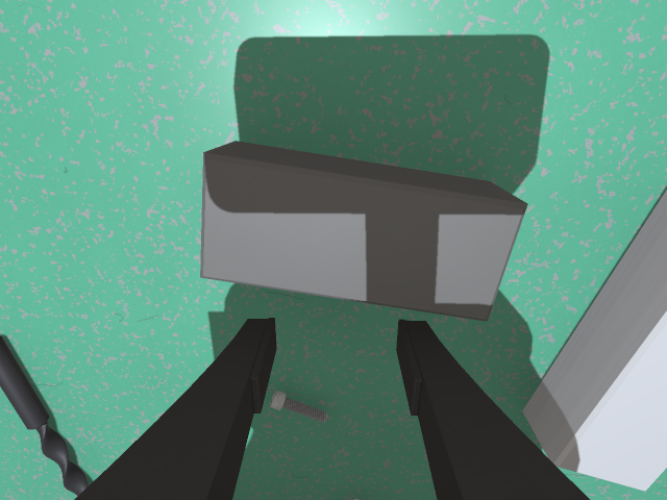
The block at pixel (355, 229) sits 9 centimetres from the camera.
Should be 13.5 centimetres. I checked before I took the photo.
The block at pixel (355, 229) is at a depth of 13.5 centimetres.
